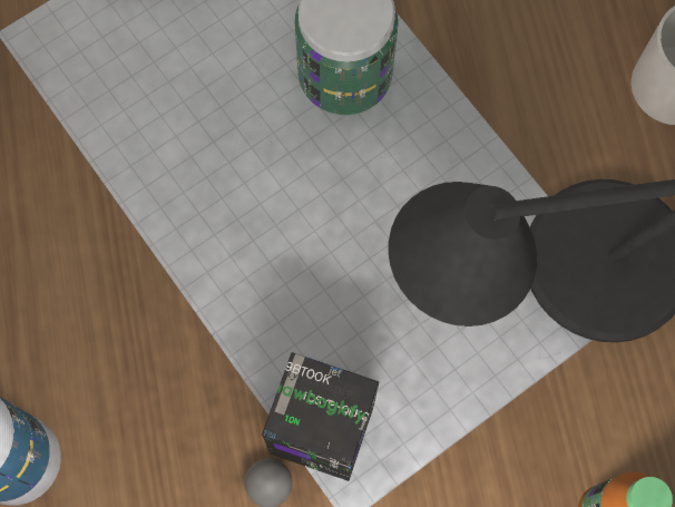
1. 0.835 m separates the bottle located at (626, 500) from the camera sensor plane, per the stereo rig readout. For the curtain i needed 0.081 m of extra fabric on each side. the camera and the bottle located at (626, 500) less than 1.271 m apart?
Yes
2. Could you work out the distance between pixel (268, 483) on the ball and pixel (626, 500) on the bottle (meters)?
Straight line: 0.282 m.
